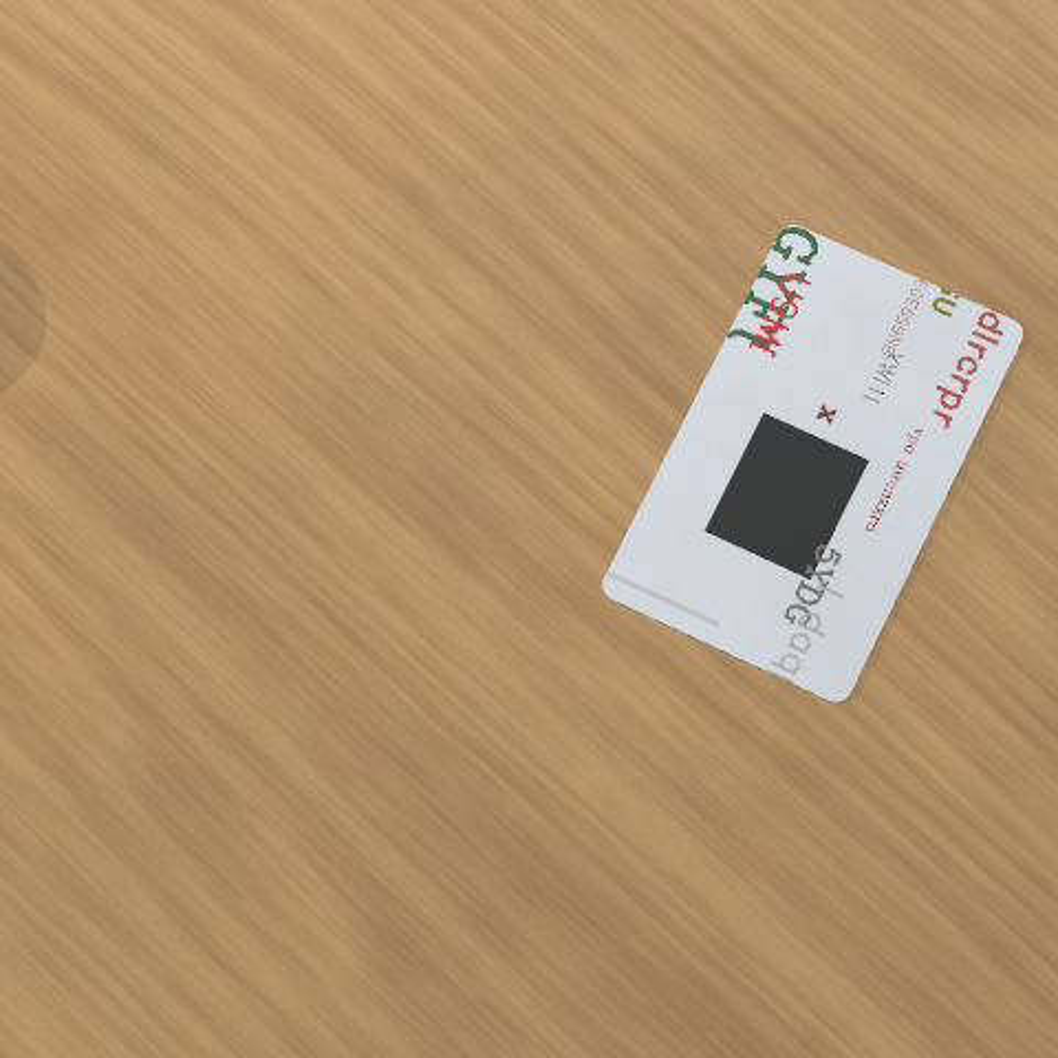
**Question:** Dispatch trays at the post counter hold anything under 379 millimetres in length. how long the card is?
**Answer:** 86 millimetres

